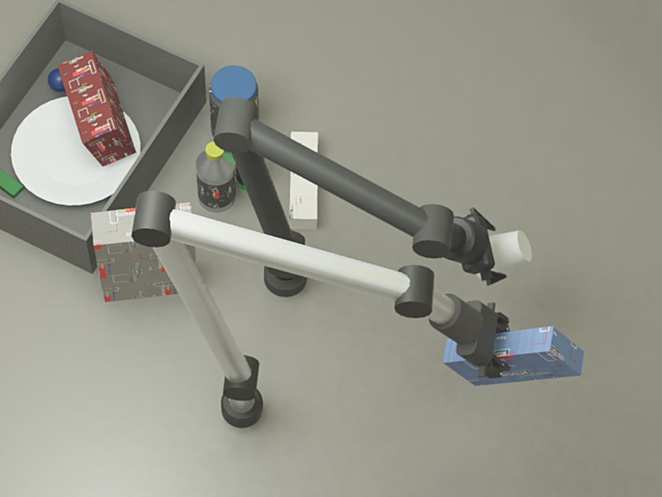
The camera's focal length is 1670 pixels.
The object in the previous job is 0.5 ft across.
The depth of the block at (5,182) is 9.6 ft.
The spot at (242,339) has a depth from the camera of 9.2 ft.
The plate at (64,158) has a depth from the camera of 9.7 ft.
